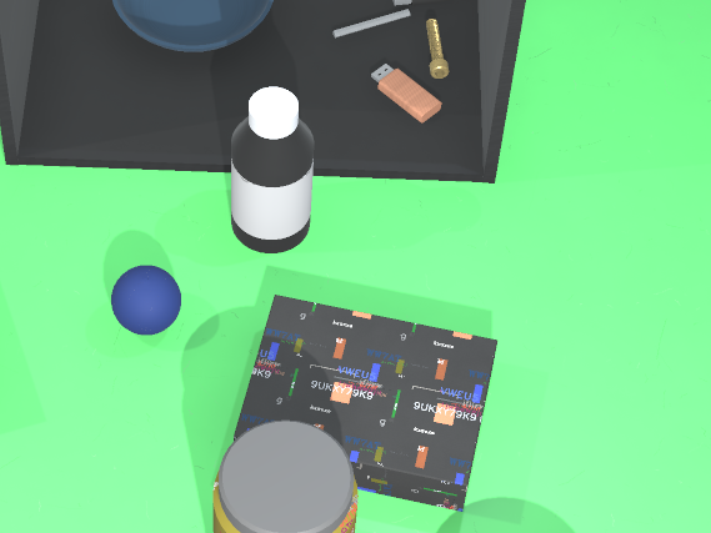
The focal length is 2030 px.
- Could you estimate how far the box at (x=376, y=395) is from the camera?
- 119 centimeters
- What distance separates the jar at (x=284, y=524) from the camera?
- 104.9 centimeters
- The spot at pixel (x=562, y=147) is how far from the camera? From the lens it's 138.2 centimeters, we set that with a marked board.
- 138.2 centimeters
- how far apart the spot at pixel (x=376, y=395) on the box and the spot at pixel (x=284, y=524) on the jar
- 16.5 centimeters
